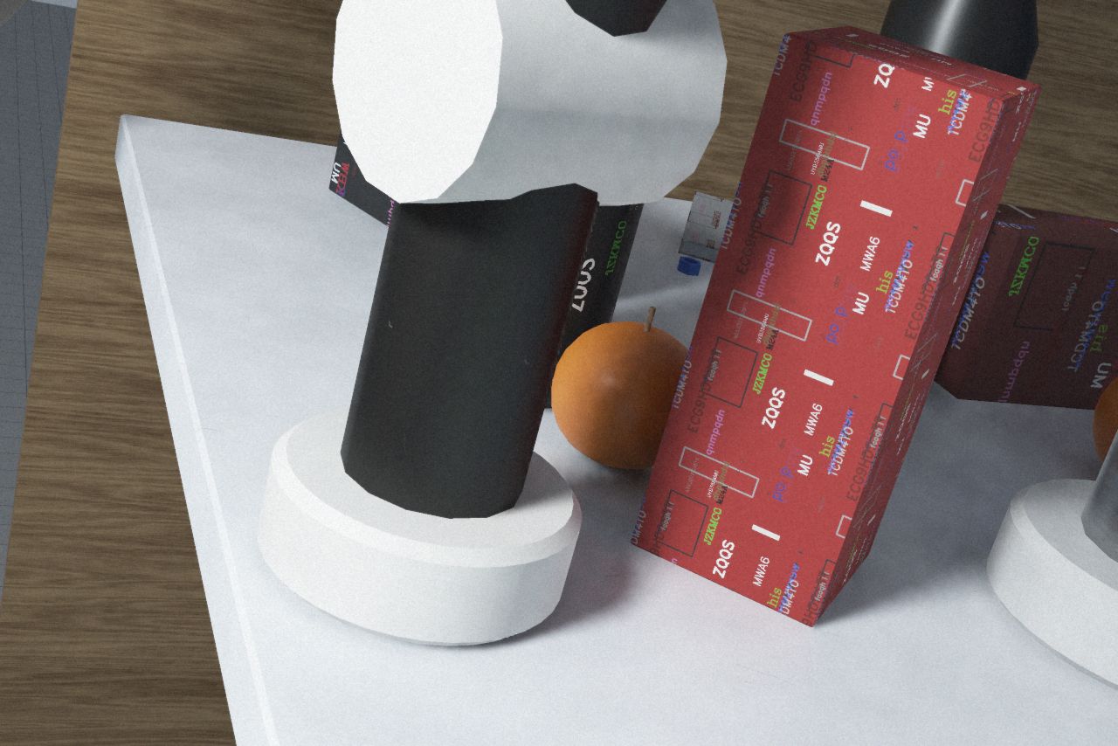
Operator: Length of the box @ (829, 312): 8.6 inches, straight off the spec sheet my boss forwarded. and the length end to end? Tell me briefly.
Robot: Using the given value, 8.6 inches.
